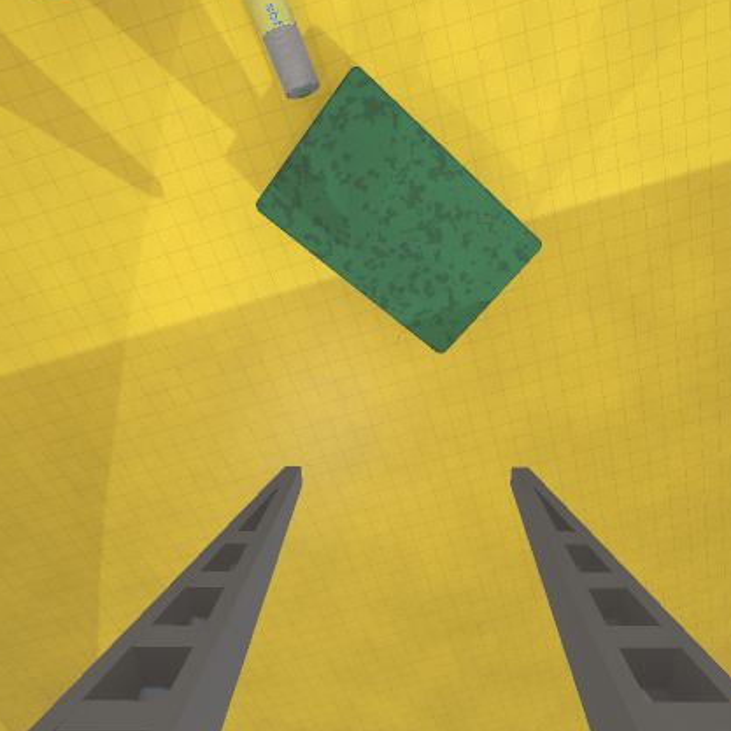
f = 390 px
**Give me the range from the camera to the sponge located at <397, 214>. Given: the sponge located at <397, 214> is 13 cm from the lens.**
13 cm

